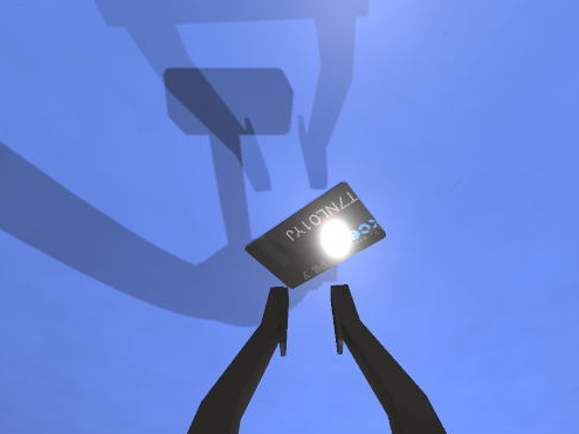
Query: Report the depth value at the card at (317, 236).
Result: 18.1 cm.
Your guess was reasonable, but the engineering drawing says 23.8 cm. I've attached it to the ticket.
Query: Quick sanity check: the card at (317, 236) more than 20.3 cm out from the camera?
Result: Yes.
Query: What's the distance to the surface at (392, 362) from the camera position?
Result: 13.2 cm.
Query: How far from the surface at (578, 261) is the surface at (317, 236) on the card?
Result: 26.1 cm.
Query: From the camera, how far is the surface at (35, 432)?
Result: 49.6 cm.
